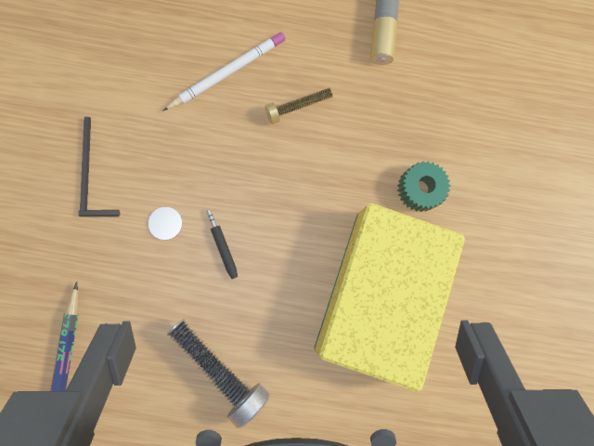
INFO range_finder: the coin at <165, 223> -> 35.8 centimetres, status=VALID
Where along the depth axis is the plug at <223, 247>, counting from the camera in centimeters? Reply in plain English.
35.3 centimetres from the camera.
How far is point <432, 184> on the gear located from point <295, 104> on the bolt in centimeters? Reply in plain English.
I get 12.2 centimetres.
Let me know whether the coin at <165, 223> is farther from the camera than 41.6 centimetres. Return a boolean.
false
